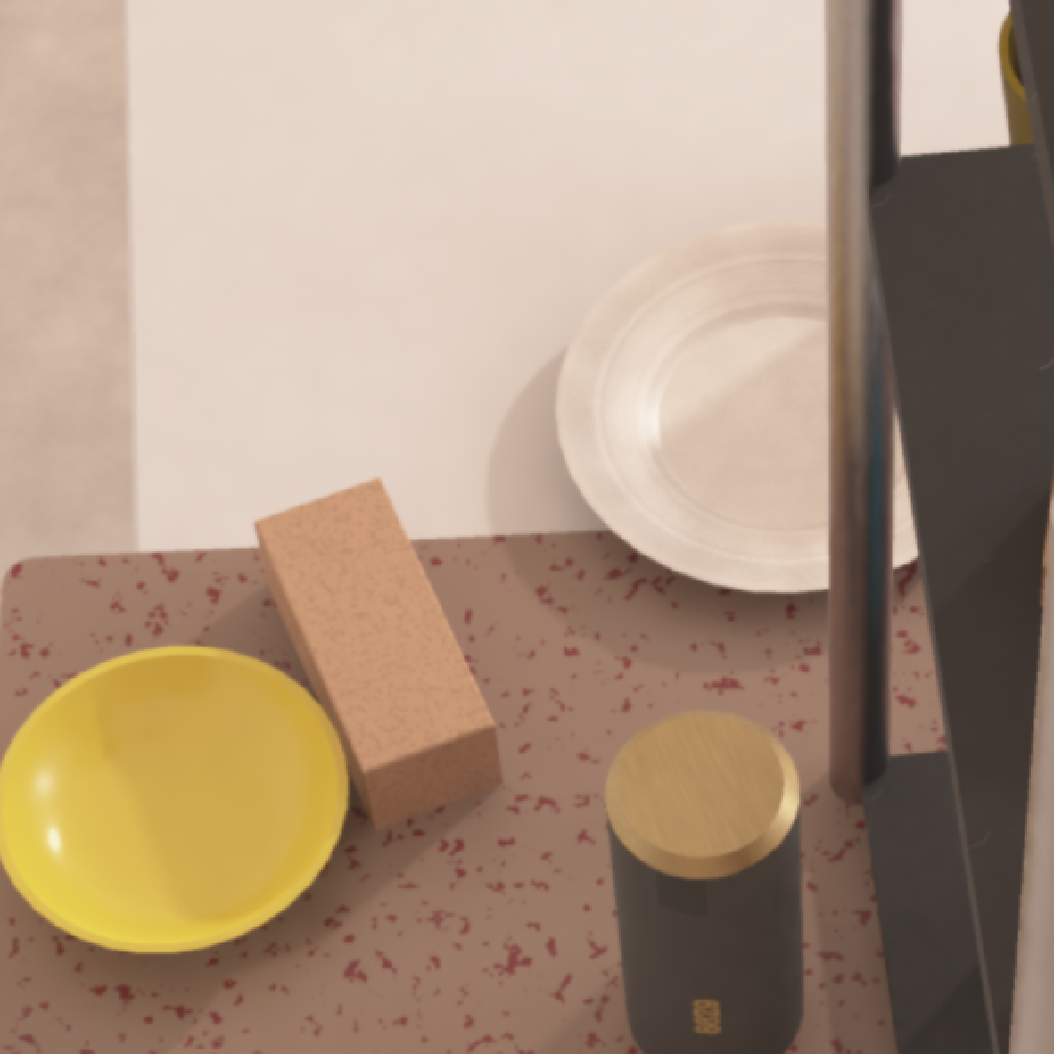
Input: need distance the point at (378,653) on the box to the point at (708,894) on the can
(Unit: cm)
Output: 18.8 cm
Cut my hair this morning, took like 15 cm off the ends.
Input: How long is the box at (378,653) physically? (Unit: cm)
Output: 10.6 cm
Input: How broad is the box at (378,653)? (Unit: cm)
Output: 4.5 cm
